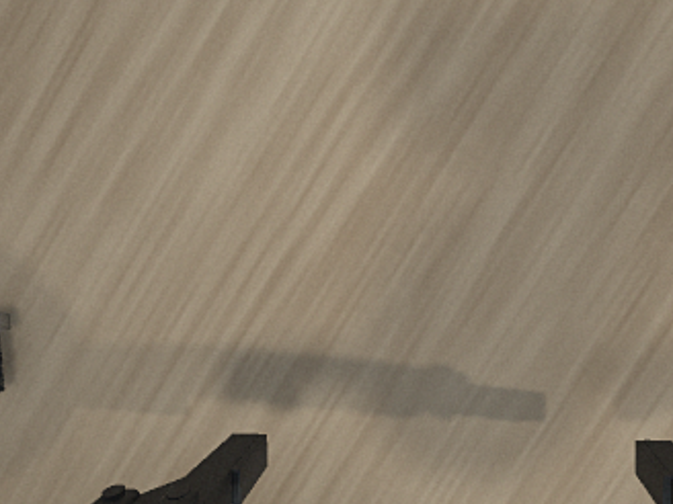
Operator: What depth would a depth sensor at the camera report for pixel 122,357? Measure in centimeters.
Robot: 19 cm
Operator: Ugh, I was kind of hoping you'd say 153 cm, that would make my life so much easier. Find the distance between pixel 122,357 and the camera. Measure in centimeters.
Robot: 19 cm
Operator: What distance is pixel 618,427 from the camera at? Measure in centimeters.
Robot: 14 cm
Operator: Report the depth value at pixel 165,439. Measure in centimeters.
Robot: 18 cm
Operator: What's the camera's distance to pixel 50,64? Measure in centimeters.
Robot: 18 cm
